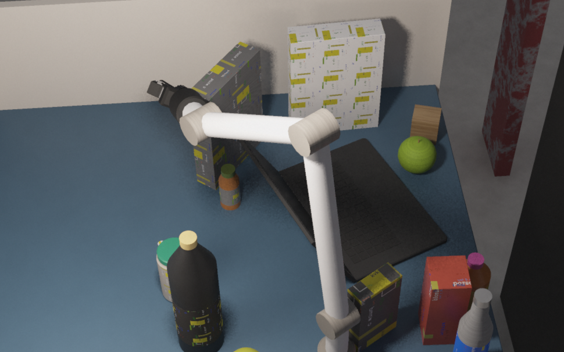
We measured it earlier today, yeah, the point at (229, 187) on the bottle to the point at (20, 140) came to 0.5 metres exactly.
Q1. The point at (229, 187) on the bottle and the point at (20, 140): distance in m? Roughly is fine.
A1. 0.5 metres

